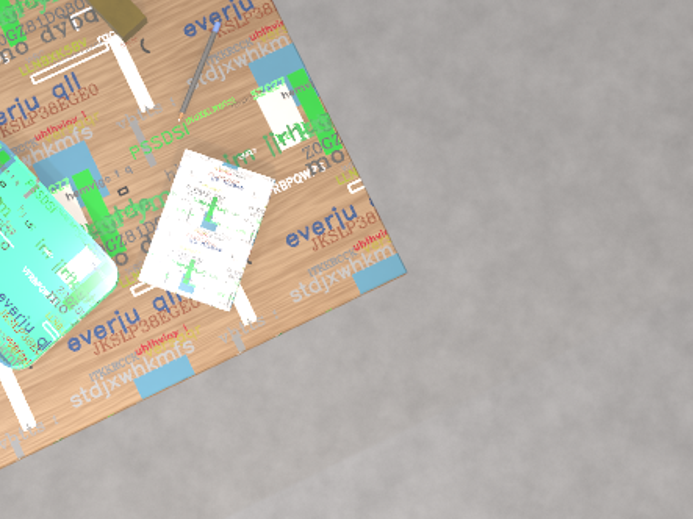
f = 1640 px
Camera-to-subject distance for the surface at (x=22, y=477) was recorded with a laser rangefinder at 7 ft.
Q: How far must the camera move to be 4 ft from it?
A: 3 ft
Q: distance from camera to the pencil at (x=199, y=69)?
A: about 5.5 ft
